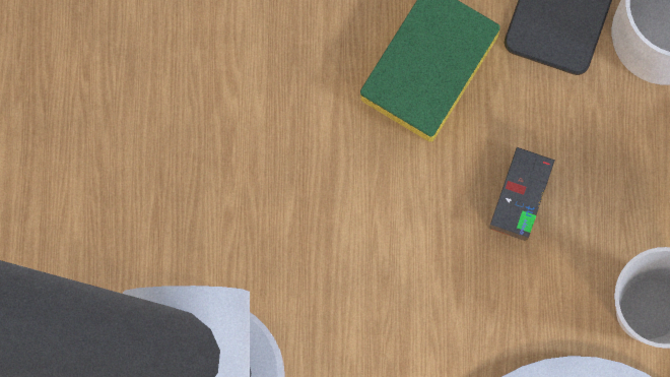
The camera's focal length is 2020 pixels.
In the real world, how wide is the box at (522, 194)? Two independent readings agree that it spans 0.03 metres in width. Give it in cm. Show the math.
Physical span = 3.0 cm (your figure)
There's nothing to calculate: the width is 3.0 cm.
